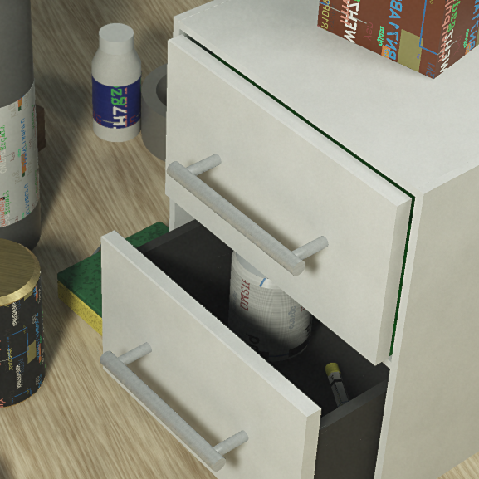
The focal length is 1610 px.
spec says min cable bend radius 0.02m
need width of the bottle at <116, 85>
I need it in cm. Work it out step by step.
Depth ≈ 141.3 cm
Endpoints: (92, 82), (140, 82)
Apparent size = 140 - 92 = 48 px
True size = depth * apparent size / focal length = 141.3 * 48 / 1610 = 4.2 cm
